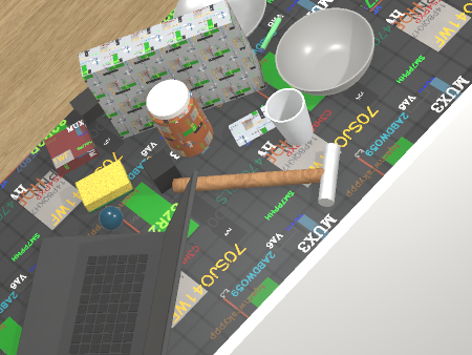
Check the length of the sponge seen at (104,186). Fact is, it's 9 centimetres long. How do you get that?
Actual size = 9.0 cm (from the question)
There's nothing to calculate: the length is 9.0 cm.
